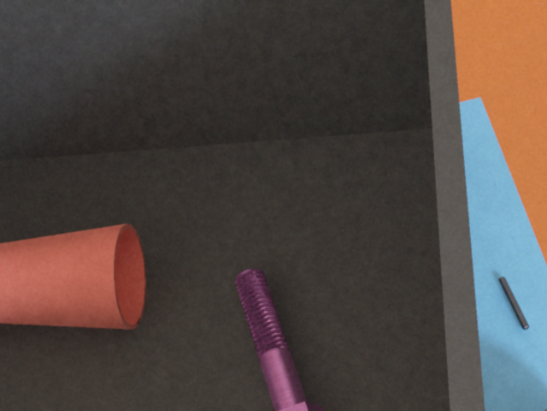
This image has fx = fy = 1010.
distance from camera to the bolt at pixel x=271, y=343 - 608 mm
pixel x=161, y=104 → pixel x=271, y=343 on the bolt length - 190 mm
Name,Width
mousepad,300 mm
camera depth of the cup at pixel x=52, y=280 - 618 mm
